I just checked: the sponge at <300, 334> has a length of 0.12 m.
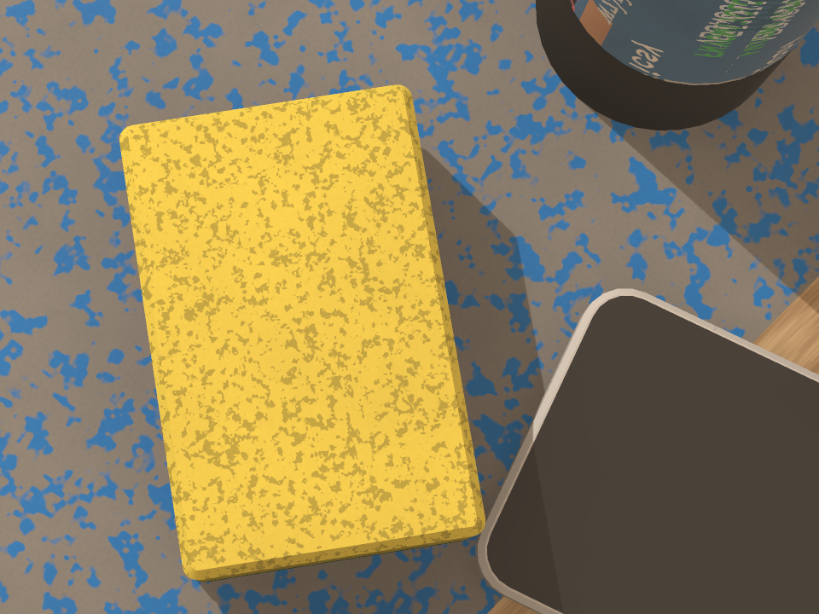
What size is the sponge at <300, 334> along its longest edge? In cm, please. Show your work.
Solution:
Real span = 12.0 cm (as stated)
Answer: 12.0 cm
